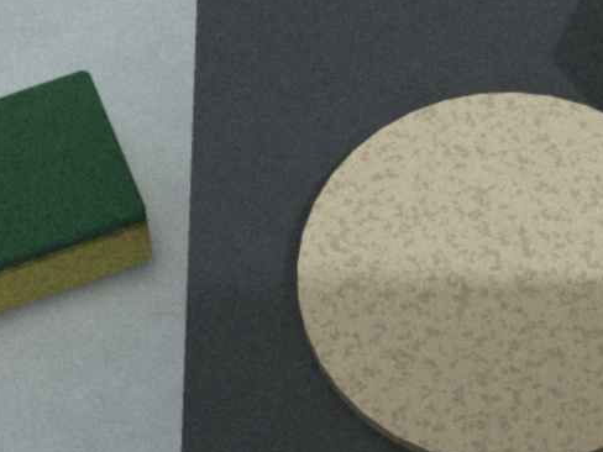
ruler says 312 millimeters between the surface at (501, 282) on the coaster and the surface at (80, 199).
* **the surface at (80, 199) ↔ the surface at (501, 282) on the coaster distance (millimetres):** 312
